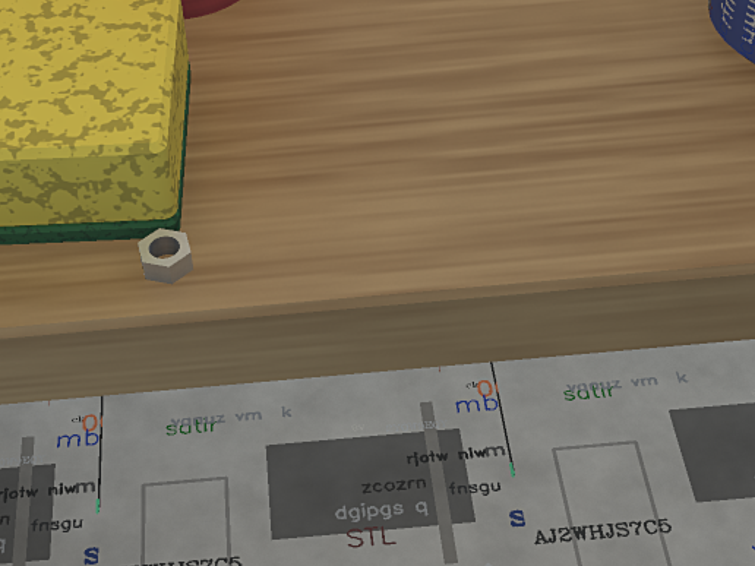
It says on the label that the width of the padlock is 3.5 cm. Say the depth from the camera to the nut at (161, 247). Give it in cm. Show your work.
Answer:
True size ≈ 1.2 cm
Edge pixels: (142, 260), (188, 251)
Size in pixels = √((188 − 142)² + (260 − 251)²) = 47 px
Focal length ≈ 1520 px
Distance = focal length × true size ÷ size in pixels = 1520 × 1.2 ÷ 47 = 38.8 cm
